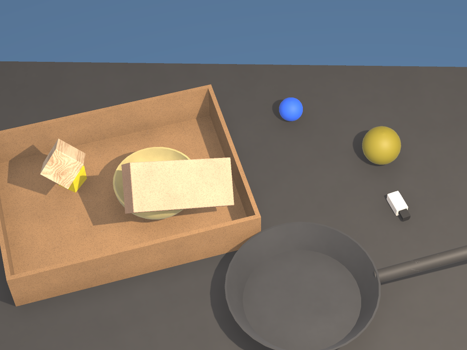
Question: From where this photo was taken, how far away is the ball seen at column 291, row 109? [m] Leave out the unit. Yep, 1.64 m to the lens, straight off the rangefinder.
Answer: 1.64

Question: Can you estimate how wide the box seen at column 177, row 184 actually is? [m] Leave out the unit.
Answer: 0.07

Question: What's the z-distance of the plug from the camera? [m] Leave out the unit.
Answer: 1.55

